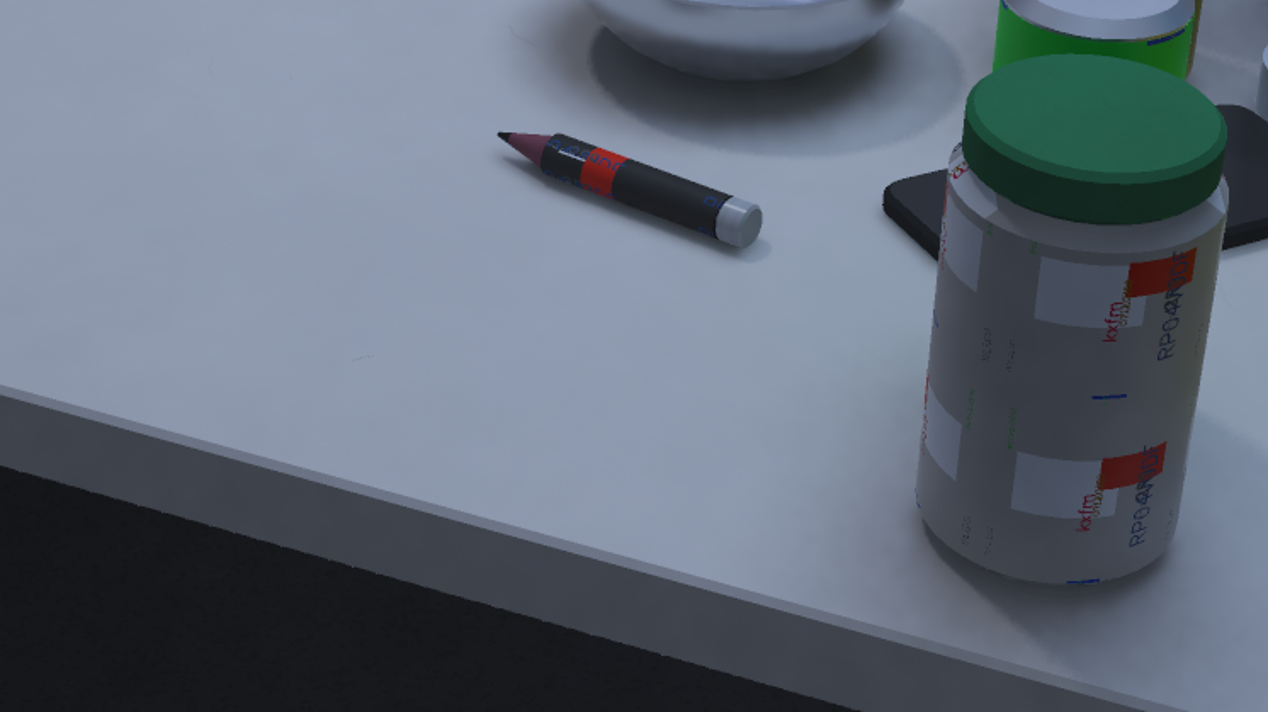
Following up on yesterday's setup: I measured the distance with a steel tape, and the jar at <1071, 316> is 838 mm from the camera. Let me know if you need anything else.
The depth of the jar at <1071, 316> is 838 mm.
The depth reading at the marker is 1093 mm.
